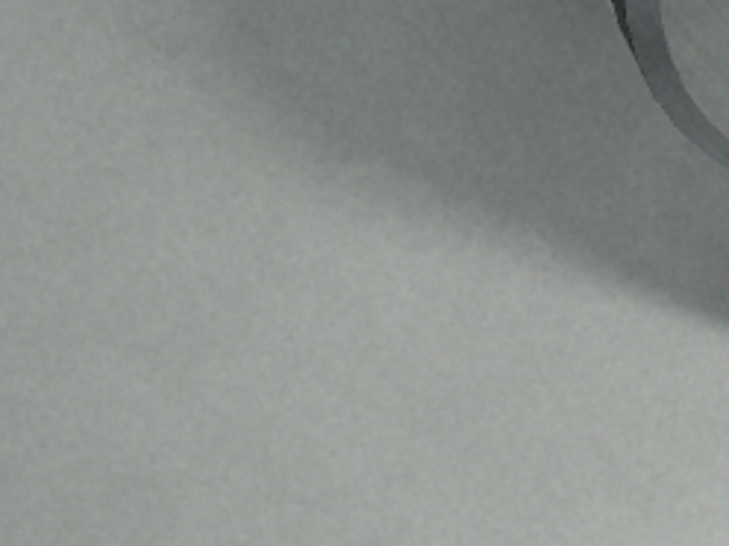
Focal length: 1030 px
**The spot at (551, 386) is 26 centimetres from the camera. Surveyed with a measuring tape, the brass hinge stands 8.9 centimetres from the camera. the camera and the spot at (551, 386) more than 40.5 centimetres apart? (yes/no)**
No

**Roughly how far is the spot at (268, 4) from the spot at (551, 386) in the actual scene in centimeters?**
11.4 centimetres

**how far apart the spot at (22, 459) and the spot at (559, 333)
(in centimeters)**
14.9 centimetres

